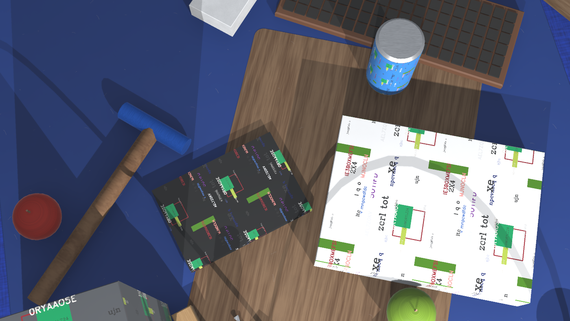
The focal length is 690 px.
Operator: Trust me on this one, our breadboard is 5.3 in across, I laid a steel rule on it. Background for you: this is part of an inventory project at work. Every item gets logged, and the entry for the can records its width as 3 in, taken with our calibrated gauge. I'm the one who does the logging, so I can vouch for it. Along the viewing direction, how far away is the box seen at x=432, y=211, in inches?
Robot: around 44 in
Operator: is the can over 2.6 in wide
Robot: yes
